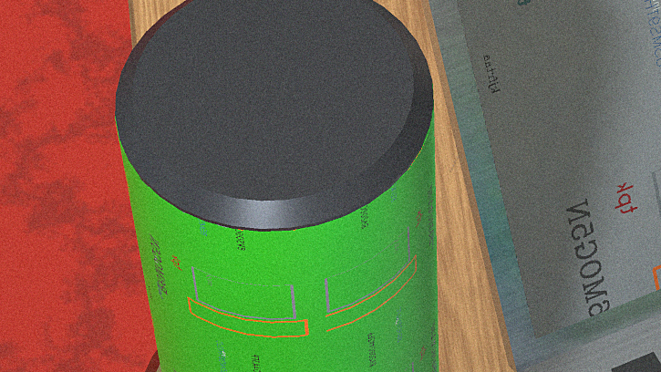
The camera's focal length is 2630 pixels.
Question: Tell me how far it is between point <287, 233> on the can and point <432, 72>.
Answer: About 45.5 centimetres, straight-line.

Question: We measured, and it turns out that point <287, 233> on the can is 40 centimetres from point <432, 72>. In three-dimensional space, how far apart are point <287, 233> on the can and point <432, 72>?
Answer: I get 40 centimetres.

